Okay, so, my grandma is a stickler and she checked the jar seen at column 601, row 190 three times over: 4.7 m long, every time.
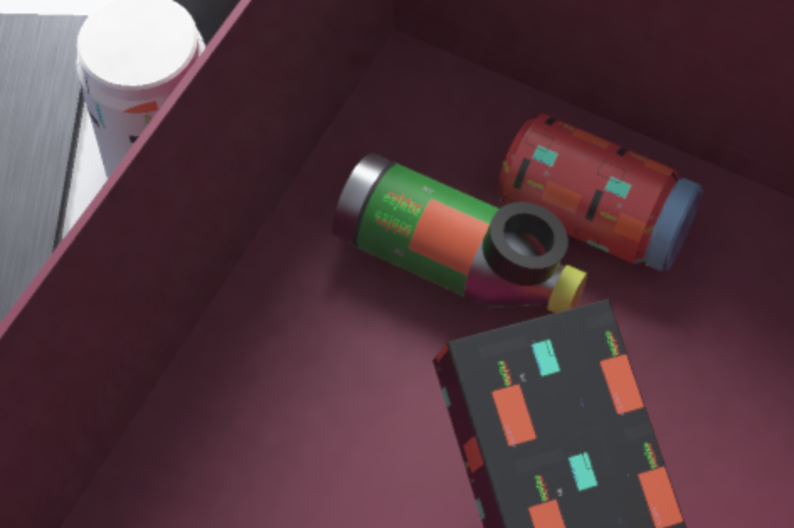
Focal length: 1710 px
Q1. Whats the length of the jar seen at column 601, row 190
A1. It looks closer to 4.7 inches, so I'd double-check that 4.7 m.

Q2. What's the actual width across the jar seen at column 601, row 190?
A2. 2.5 inches

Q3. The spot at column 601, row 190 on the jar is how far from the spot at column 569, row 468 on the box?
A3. 8.4 inches

